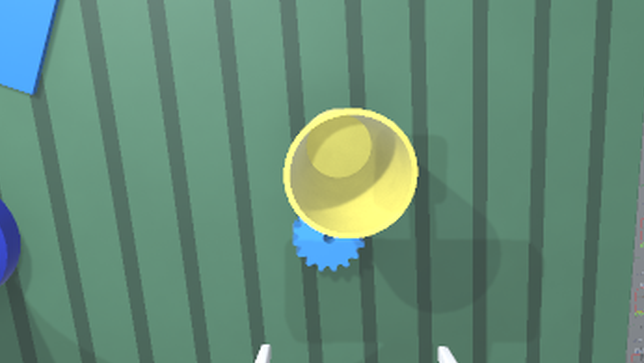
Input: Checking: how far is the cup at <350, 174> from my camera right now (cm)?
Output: The depth of the cup at <350, 174> is 34.6 cm.
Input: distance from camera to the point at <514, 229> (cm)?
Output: Relative to the camera, the point at <514, 229> sits at a depth of 36.9 cm.
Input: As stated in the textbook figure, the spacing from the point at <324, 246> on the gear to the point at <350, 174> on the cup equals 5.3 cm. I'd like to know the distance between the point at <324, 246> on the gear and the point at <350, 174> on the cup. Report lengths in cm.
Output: The distance from the point at <324, 246> on the gear to the point at <350, 174> on the cup is 5.3 cm.
